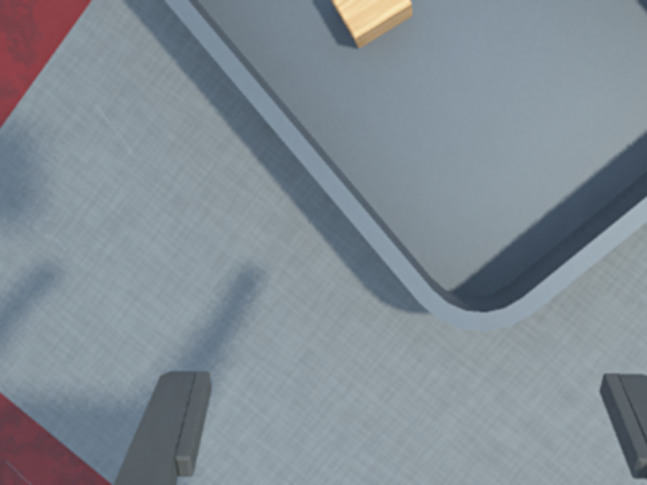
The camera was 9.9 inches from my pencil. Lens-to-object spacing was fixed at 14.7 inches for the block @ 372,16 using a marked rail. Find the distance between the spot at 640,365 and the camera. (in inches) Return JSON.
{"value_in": 15.4}

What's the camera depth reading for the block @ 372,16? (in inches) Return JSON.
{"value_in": 14.7}

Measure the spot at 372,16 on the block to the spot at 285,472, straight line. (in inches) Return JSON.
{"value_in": 9.6}

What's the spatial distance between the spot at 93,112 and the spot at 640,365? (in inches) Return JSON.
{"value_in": 12.6}

